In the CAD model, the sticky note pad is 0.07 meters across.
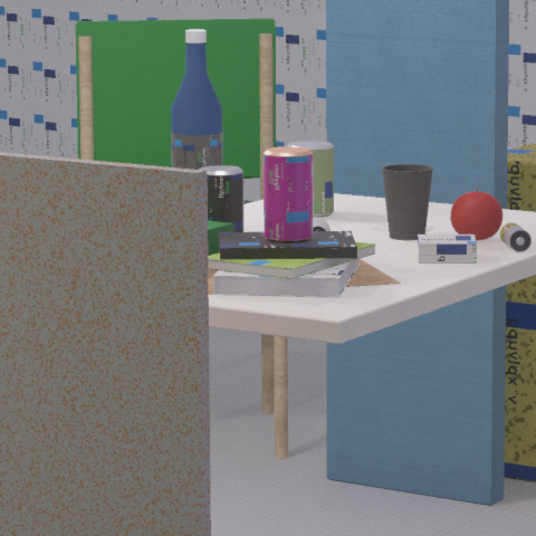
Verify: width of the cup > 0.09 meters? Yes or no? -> no
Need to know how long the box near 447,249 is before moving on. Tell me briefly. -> The longest visible dimension of the box near 447,249 is 0.08 meters.
